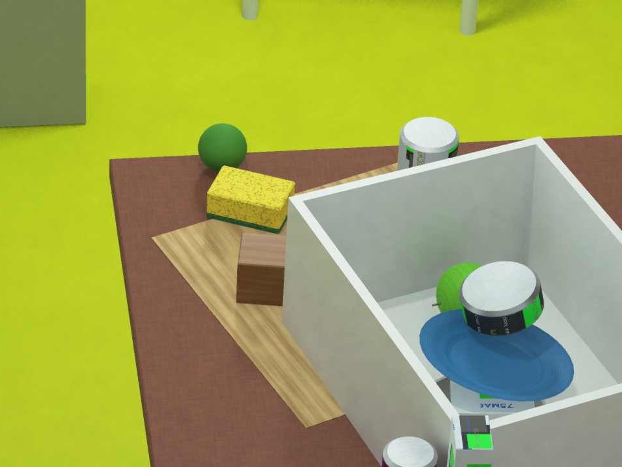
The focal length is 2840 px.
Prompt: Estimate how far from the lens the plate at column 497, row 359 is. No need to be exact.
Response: Approximately 2.9 m

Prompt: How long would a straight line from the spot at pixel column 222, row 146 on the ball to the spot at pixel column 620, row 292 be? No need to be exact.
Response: Approximately 0.5 m

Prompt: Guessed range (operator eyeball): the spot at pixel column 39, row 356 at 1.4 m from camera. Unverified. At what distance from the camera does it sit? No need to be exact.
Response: Approximately 4.2 m

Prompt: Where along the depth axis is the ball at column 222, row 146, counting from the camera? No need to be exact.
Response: Approximately 3.2 m

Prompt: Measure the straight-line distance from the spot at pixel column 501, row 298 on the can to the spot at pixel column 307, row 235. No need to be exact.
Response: Approximately 0.2 m

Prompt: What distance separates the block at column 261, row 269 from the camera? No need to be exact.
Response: Approximately 3.1 m

